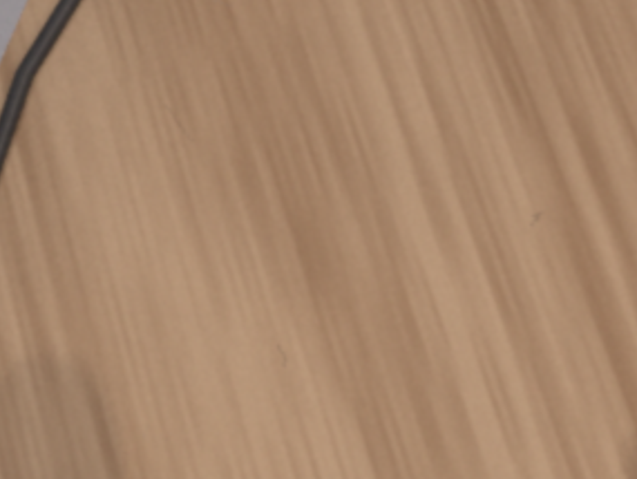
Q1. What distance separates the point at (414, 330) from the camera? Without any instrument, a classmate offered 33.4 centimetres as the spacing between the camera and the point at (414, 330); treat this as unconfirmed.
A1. 30.9 centimetres

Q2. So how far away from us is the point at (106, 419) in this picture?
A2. 32.1 centimetres

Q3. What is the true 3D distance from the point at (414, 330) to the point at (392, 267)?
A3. 1.8 centimetres

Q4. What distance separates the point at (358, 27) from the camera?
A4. 33.4 centimetres

